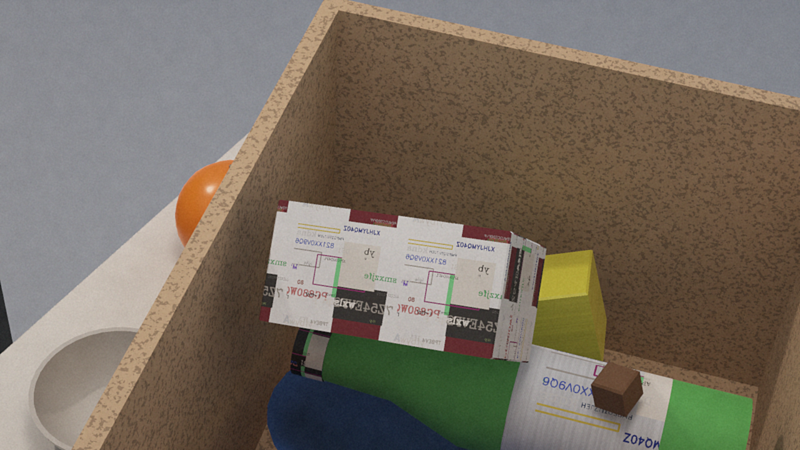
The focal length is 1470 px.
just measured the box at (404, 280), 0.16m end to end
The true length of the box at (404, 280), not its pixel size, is 0.16m.
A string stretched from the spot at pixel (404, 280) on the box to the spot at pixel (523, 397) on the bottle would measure 0.118m.
